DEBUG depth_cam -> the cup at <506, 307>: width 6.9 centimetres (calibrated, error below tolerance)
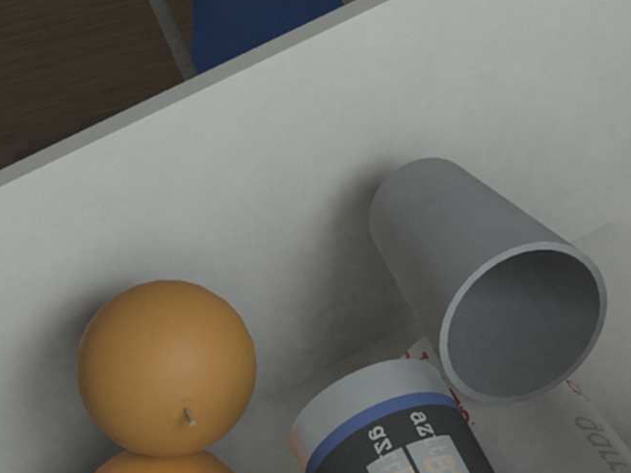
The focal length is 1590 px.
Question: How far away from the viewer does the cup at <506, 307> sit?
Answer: 71.3 centimetres

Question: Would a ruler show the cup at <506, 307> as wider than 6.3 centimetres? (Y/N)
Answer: Y

